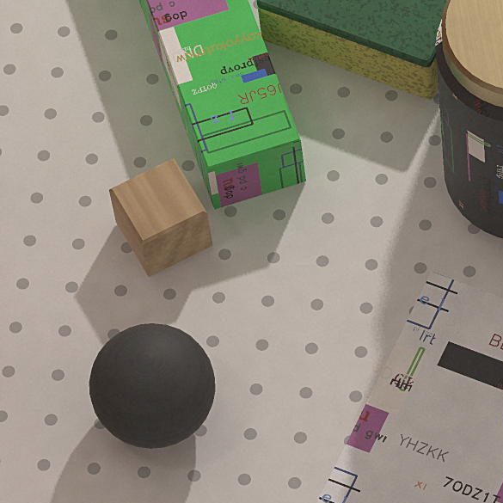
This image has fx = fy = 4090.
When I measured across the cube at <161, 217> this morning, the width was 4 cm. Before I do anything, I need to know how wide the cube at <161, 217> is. 4 cm.
